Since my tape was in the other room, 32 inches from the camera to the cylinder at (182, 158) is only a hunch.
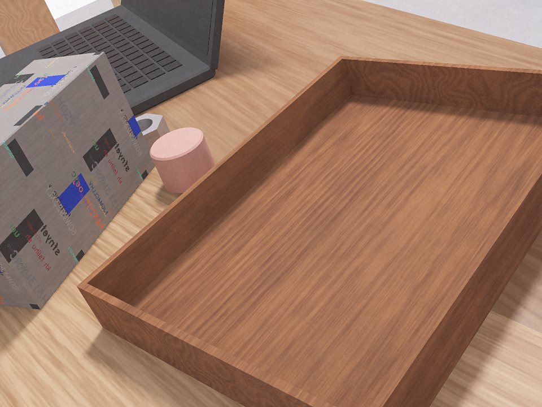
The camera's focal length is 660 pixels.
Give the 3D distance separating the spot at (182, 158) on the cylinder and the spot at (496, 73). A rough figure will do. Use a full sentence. A string stretched from the spot at (182, 158) on the cylinder to the spot at (496, 73) would measure 9 inches.
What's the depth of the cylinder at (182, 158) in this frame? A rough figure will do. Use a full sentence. The distance between the lens and the cylinder at (182, 158) is 19 inches.
